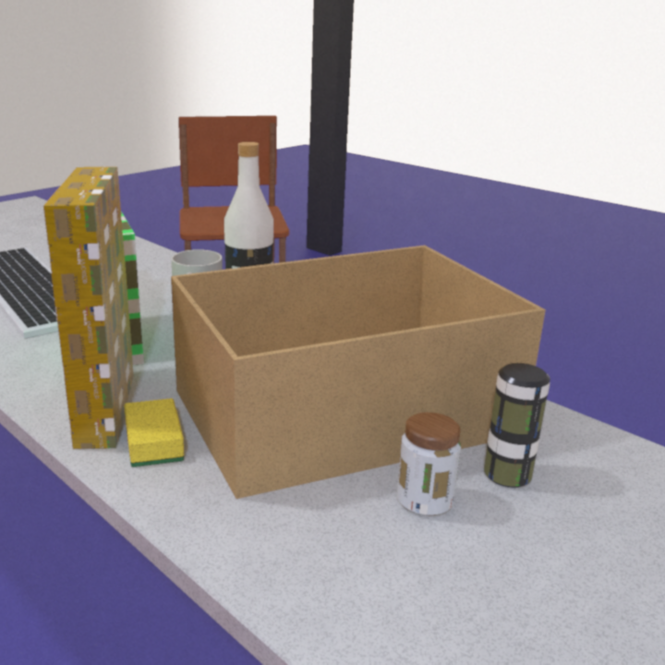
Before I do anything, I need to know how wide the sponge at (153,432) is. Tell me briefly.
The width of the sponge at (153,432) is 6.1 cm.
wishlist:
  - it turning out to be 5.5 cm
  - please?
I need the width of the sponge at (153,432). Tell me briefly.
Edge to edge, the sponge at (153,432) spans 6.1 cm.
